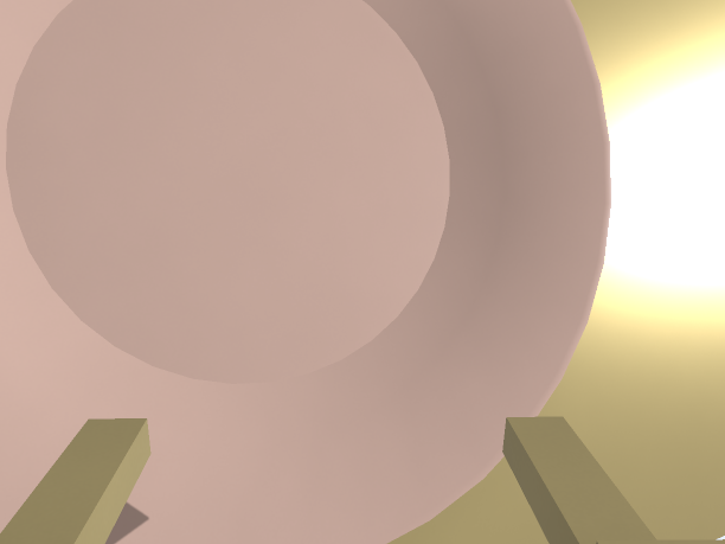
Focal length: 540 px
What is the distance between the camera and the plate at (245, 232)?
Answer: 17.3cm.
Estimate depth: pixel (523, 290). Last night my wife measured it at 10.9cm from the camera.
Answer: 10.9cm.
